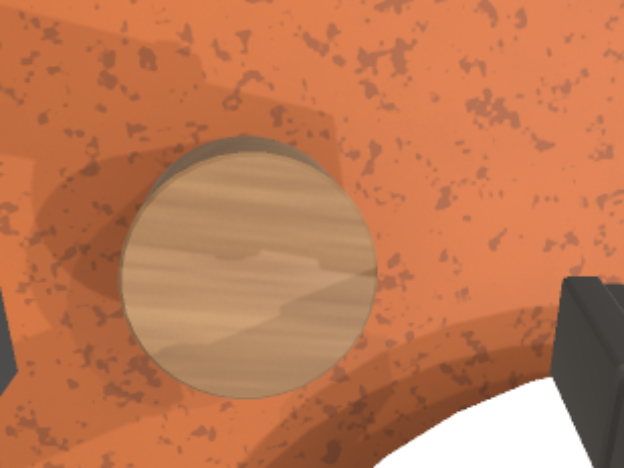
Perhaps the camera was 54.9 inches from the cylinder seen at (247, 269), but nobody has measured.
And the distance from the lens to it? 5.8 inches
